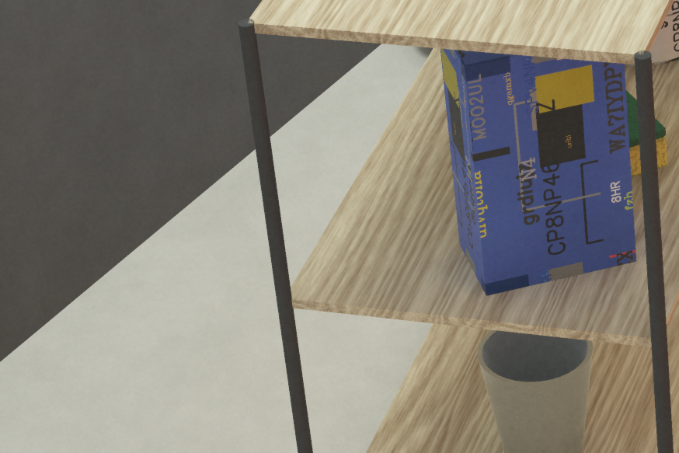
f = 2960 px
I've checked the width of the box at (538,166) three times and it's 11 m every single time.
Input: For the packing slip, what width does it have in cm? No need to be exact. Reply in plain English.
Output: Roughly 11cm. The 11 m figure must have the wrong number or unit.
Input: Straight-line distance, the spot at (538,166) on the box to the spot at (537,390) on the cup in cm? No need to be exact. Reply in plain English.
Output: 21cm or so.
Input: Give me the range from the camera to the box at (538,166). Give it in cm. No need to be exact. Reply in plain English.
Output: The depth is 171cm.
